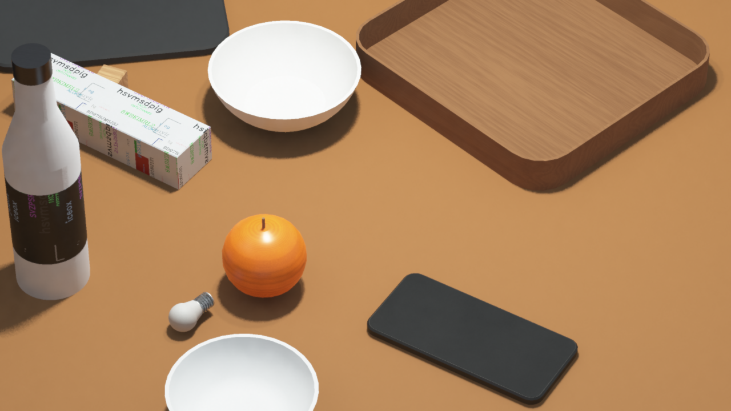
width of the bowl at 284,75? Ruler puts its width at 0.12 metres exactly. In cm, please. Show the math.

True size = 12.0 cm (given)
There's nothing to calculate: the width is 12.0 cm.
